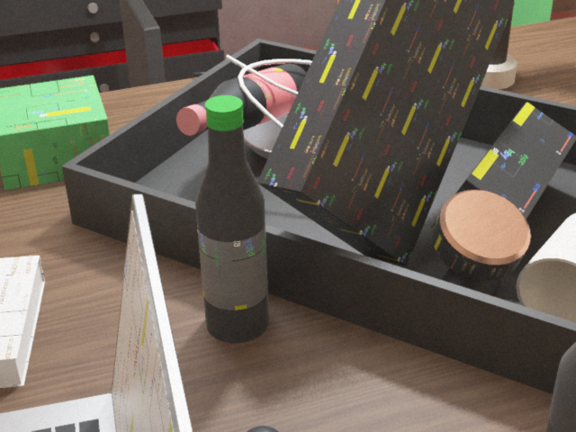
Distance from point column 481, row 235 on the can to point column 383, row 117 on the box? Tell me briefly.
It's about 14.1 centimeters.
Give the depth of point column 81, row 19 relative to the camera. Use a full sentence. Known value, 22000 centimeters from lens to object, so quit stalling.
I think there's been a mix-up: it looks like 242.3 centimeters, not 22000 centimeters.
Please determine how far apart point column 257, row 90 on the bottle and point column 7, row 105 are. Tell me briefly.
roughly 31.2 centimeters
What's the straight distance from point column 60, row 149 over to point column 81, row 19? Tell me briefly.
149.1 centimeters or so.
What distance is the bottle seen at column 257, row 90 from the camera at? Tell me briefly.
Looks like 100.6 centimeters.
